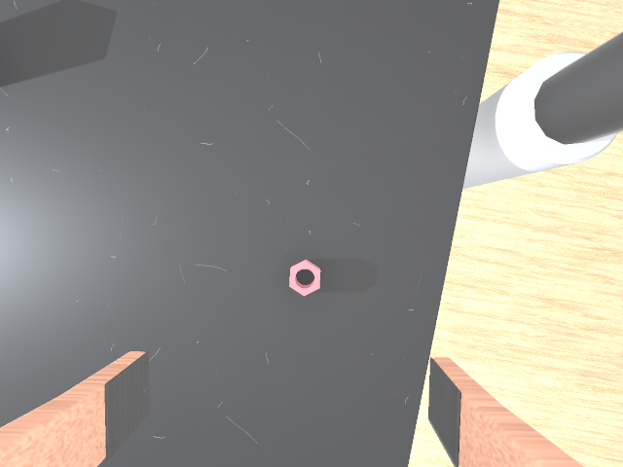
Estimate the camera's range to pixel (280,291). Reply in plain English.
Depth: 10.3 inches.
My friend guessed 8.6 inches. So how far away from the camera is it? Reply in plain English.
10.3 inches or so.
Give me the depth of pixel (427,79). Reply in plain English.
Roughly 10 inches from the viewpoint.
